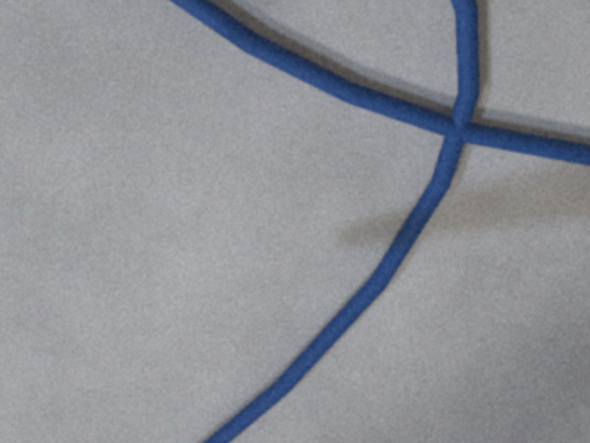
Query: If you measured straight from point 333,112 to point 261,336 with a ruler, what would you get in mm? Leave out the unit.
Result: 67
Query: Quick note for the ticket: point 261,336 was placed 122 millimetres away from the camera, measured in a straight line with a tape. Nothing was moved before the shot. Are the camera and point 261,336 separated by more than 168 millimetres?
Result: nope
